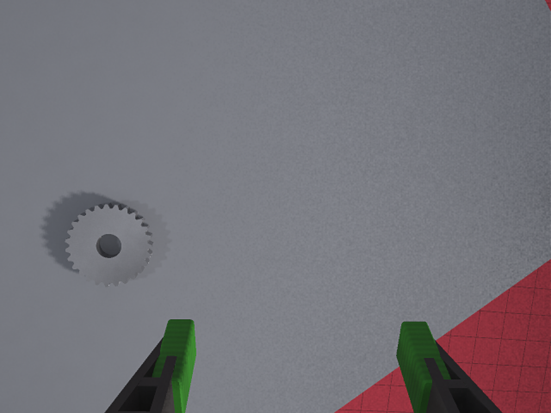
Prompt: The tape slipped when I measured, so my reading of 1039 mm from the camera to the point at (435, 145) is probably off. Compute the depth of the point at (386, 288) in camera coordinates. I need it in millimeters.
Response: 335 mm from the camera.

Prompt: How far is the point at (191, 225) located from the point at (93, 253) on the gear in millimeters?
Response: Roughly 61 mm.

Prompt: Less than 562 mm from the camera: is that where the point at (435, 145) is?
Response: Yes.

